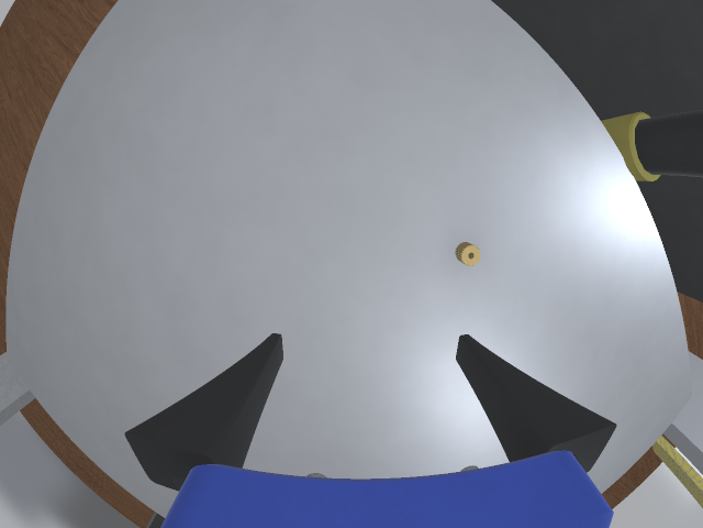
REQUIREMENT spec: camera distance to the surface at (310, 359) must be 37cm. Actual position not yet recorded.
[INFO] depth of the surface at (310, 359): 30.5cm
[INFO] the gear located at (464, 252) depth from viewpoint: 25.6cm
